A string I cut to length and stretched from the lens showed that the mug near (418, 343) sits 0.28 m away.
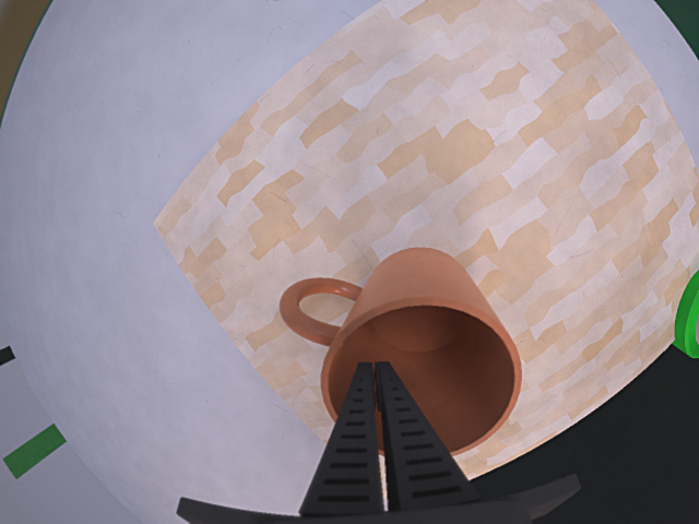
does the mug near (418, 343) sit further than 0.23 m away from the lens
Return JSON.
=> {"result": true}
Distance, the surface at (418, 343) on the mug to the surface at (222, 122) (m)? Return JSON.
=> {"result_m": 0.302}
